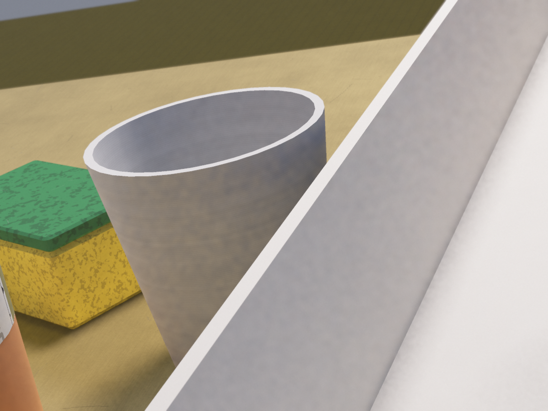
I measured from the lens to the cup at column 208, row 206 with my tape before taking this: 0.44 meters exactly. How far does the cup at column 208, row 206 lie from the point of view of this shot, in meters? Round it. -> 0.44
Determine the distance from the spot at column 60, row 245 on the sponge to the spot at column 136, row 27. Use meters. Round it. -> 4.82
